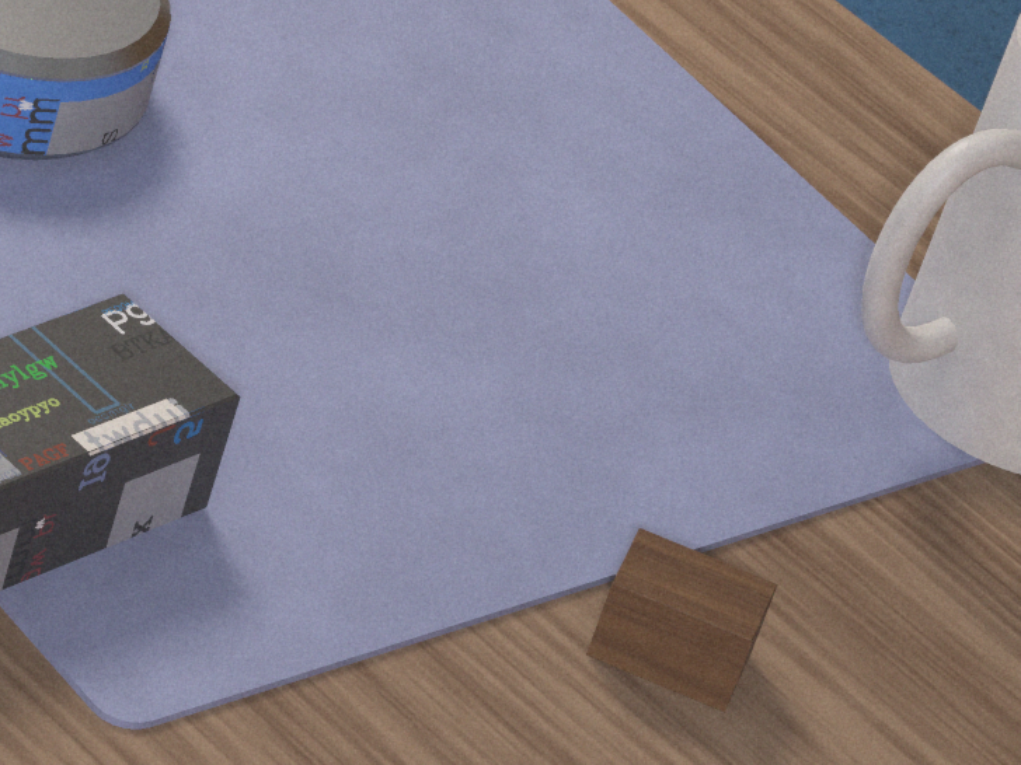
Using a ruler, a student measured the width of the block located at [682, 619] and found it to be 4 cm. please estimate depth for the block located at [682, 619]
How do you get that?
True size = 4.0 cm (from the question)
Opposite edges: (610, 590), (752, 648)
Apparent size = sqrt((752 - 610)**2 + (648 - 590)**2) = 153 px
Focal length ~ 5590 px
Distance = focal length * true size / apparent size = 5590 * 4.0 / 153 = 146.1 cm
